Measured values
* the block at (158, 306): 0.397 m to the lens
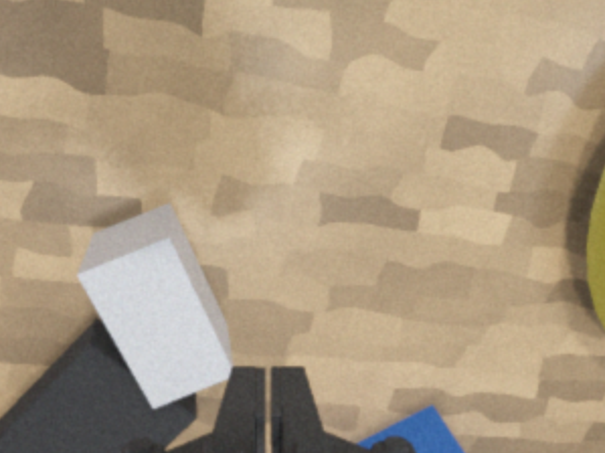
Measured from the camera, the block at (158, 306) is 0.397 m away.
